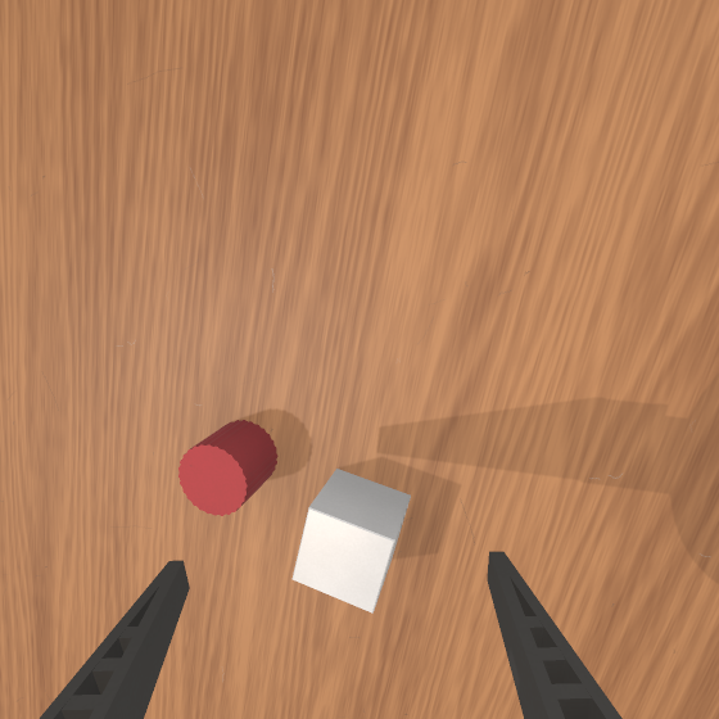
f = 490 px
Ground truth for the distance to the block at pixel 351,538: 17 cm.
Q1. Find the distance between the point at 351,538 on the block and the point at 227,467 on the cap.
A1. Straight line: 5.3 cm.

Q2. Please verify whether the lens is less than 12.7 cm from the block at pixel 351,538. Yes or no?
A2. no

